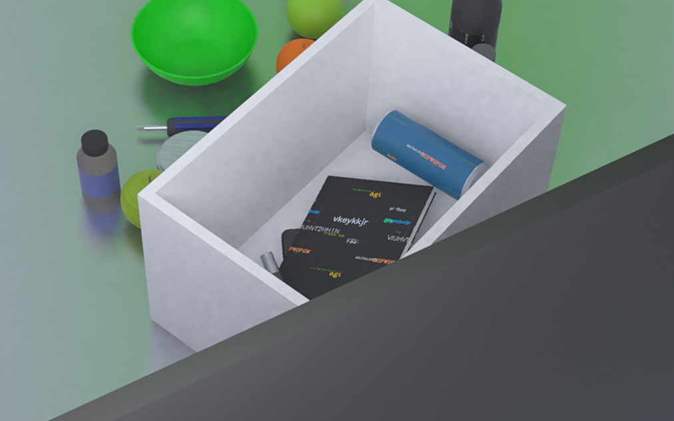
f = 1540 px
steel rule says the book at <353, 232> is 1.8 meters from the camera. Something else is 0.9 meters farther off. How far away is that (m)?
2.7 meters
